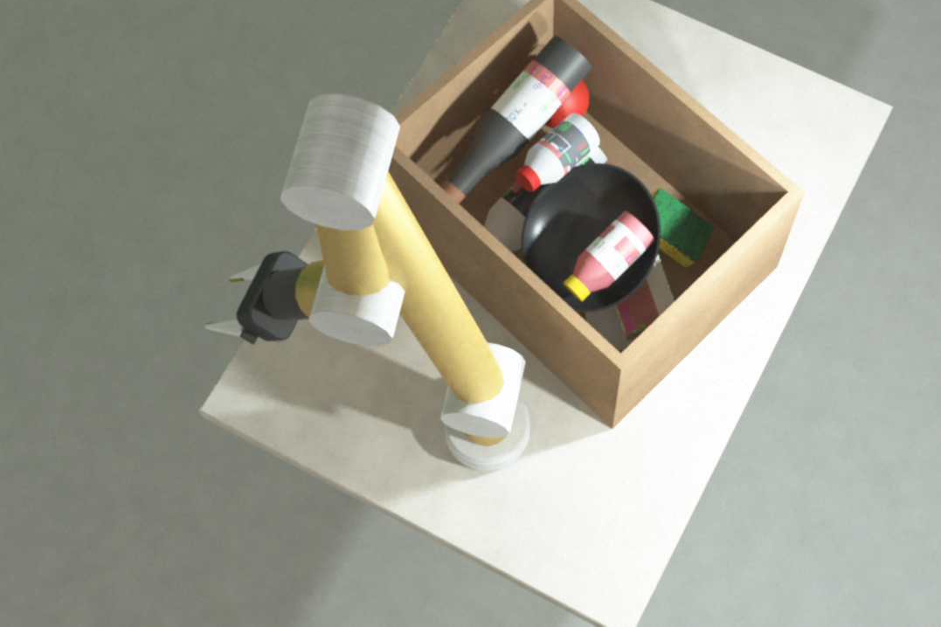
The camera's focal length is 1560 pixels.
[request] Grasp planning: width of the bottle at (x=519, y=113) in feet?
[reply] 0.2
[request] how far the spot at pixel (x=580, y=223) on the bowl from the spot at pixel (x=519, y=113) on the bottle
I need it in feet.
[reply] 0.5
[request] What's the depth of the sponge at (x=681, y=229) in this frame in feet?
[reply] 6.3
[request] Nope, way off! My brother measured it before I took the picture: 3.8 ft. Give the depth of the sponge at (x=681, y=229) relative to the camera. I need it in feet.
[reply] 3.8
